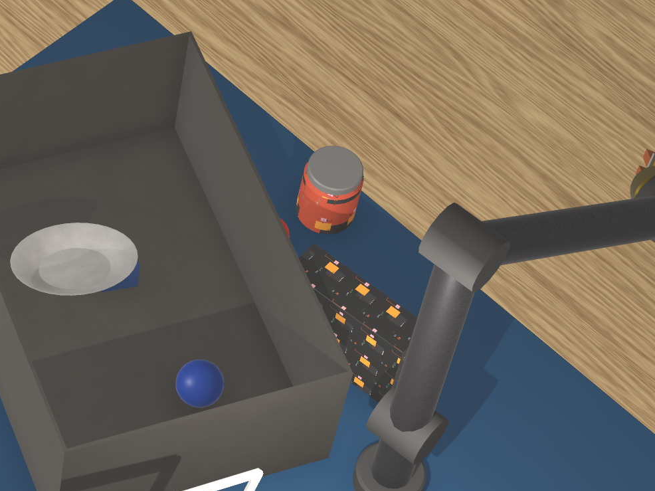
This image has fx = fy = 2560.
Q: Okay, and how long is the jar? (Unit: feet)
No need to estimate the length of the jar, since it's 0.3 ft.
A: 0.3 ft
